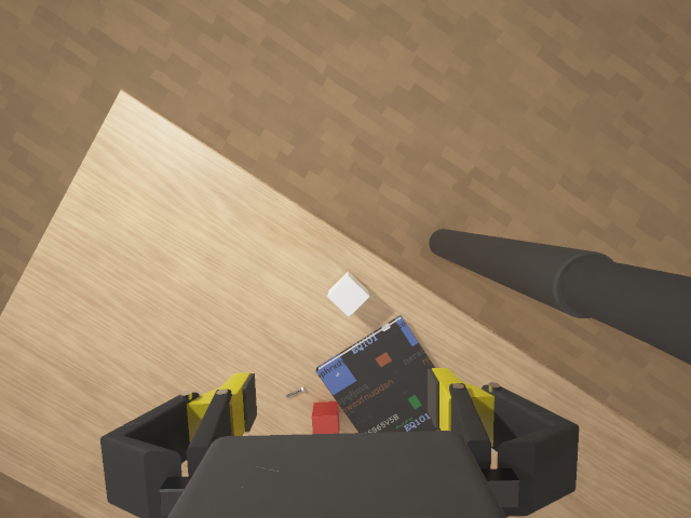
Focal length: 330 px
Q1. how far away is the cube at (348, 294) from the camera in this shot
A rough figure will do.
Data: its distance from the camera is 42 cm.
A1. 42 cm

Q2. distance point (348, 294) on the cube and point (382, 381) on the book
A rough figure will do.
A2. 14 cm

